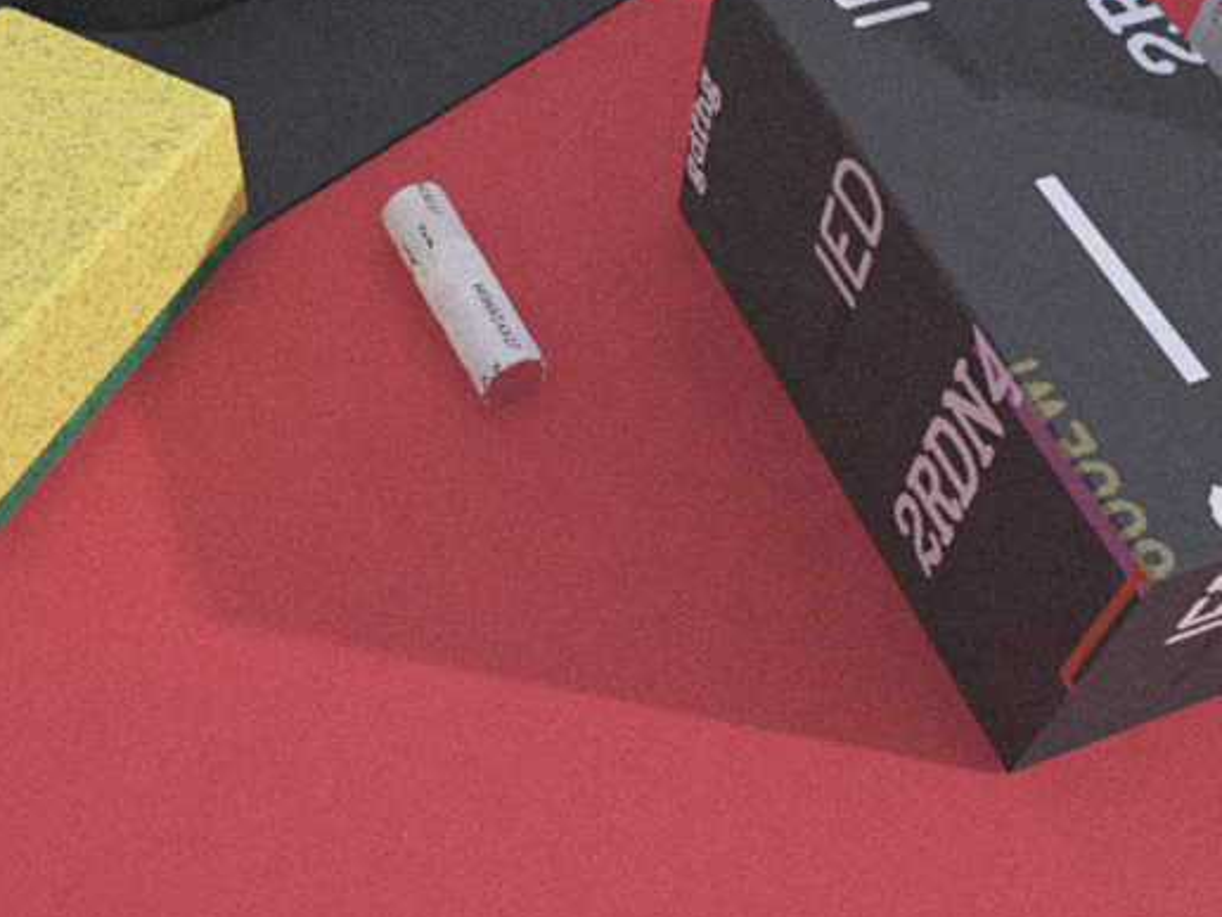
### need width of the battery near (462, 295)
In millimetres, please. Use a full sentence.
Measured across, the battery near (462, 295) comes to 13 millimetres.

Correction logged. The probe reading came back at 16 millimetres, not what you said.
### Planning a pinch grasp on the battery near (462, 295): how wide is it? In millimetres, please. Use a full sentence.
Measured across, the battery near (462, 295) comes to 16 millimetres.

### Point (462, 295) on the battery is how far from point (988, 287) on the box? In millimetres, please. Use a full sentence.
The 3D distance between point (988, 287) on the box and point (462, 295) on the battery comes to 130 millimetres.

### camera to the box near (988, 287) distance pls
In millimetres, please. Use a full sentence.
Seen from the camera, the box near (988, 287) lies at a depth of 292 millimetres.

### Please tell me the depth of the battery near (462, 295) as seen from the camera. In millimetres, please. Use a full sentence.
In camera coordinates, the battery near (462, 295) has a depth of 379 millimetres.

